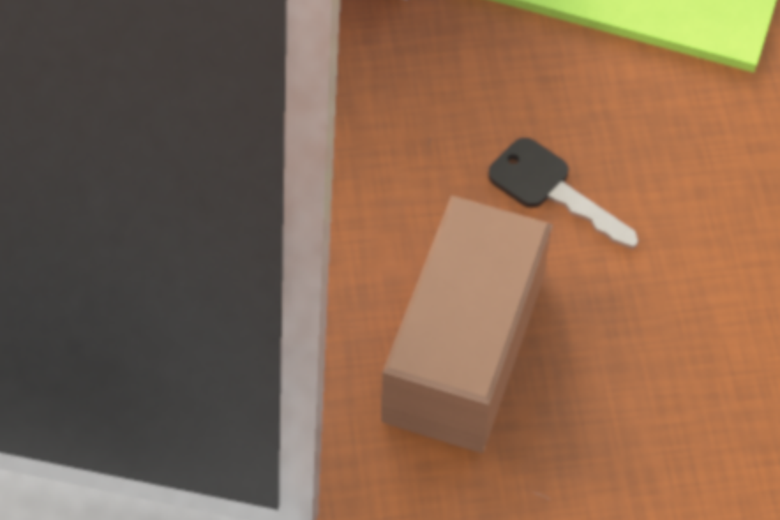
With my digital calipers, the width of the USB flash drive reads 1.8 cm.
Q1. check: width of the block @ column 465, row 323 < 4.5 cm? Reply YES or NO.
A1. YES

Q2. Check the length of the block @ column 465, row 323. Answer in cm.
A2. 6.8 cm

